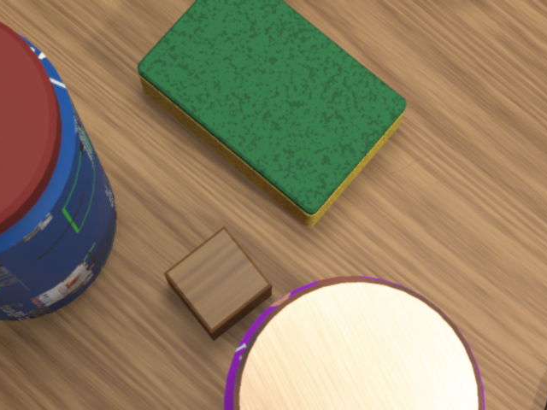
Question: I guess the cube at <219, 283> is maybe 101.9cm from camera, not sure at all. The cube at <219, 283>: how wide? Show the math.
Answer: Distance from the camera ≈ 53.4 cm
Endpoints: (187, 308), (249, 258)
Size in the image = √((249 − 187)² + (308 − 258)²) = 80 px
Focal length ≈ 1420 px
Real size = distance from the camera × size in the image ÷ focal length = 53.4 × 80 ÷ 1420 = 3.0 cm
